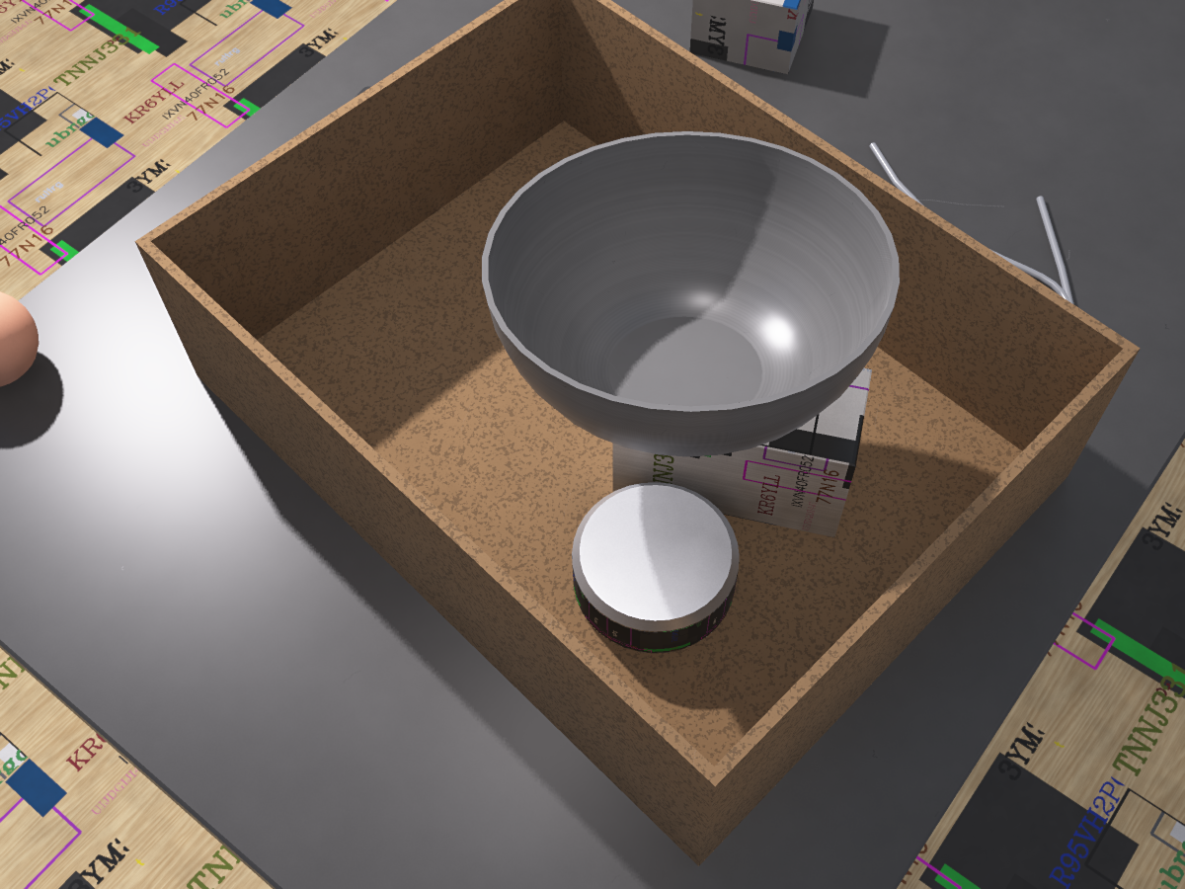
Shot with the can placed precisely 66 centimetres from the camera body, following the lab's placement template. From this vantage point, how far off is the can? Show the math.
Distance from the camera ≈ 66.0 cm (given)
So the depth is 66.0 cm.
